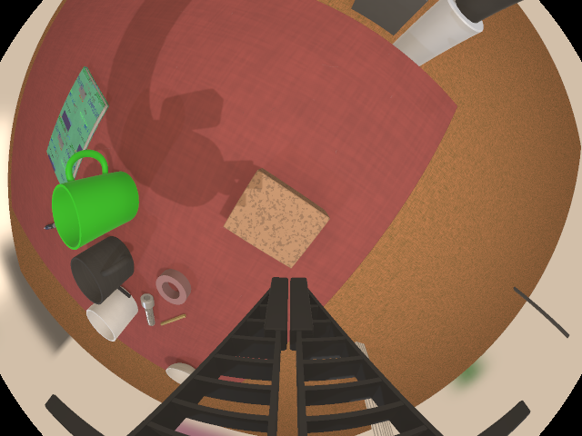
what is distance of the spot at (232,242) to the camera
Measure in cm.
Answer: 25.5
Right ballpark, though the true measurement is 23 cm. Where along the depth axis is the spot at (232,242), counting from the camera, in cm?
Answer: 23
